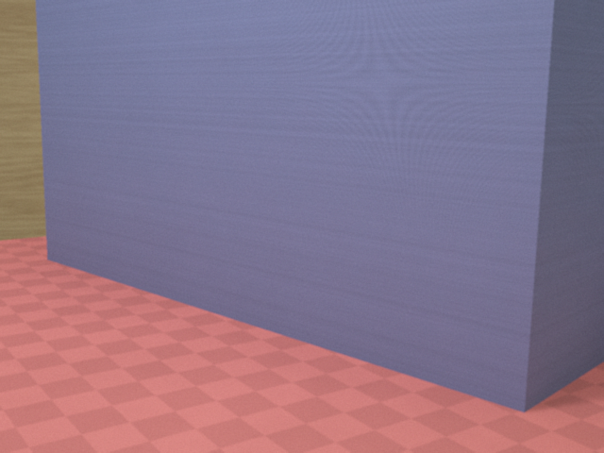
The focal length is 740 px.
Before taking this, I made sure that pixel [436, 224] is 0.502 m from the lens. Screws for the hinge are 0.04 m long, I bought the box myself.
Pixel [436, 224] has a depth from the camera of 0.502 m.
